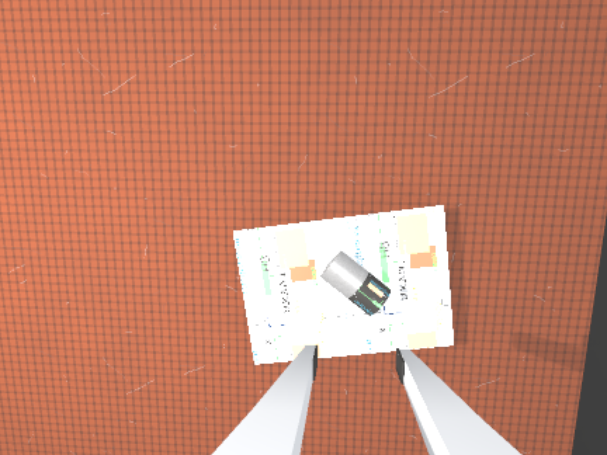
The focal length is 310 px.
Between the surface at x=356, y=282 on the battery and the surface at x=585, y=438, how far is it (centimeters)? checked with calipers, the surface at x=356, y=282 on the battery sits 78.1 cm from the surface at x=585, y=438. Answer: 78.1
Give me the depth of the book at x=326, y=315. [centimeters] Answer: 34.6
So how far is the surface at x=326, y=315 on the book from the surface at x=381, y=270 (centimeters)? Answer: 8
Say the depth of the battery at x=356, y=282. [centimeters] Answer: 30.5
